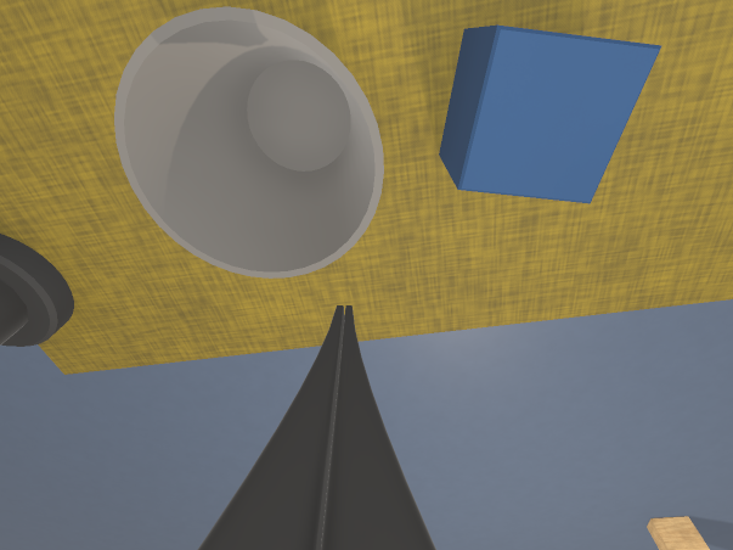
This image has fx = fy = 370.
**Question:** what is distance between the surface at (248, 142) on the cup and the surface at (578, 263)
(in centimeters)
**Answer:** 22.3 centimetres

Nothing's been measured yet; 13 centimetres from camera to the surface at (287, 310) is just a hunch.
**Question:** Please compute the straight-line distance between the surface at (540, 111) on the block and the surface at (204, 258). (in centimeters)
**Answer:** 14.3 centimetres

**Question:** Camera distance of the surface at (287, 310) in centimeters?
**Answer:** 27.6 centimetres

